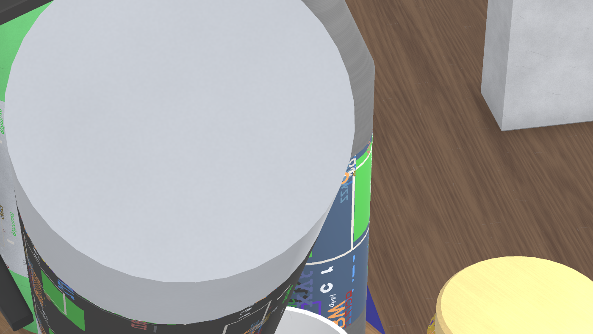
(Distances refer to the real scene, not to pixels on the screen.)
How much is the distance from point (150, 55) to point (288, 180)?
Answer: 41 millimeters.
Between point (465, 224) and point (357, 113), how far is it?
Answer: 1369 millimeters.
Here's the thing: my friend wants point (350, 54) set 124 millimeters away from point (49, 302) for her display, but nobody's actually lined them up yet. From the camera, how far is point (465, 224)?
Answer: 2177 millimeters.
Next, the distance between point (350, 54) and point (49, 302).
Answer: 402 millimeters.
